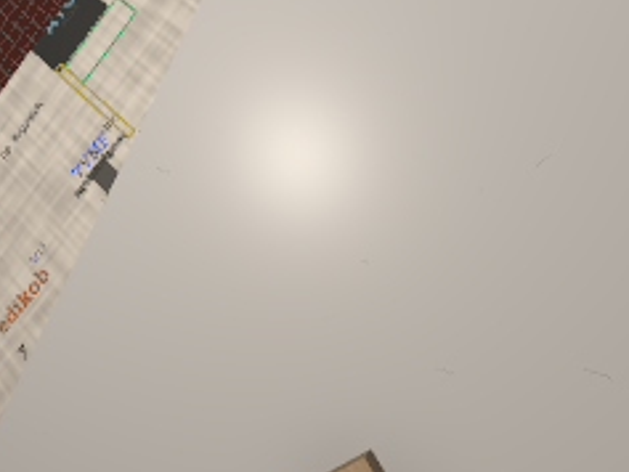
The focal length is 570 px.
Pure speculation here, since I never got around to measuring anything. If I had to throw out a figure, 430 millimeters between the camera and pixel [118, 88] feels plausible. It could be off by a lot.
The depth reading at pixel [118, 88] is 334 millimeters.
